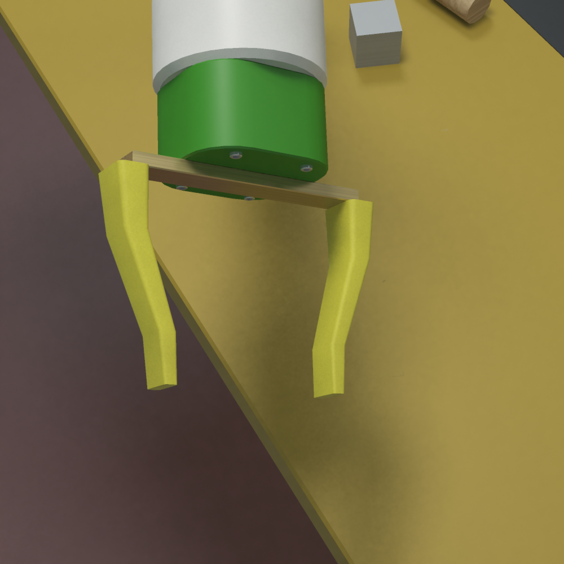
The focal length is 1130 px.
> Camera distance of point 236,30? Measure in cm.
45.2
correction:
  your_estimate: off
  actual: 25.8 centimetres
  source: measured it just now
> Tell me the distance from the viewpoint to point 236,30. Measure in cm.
25.8
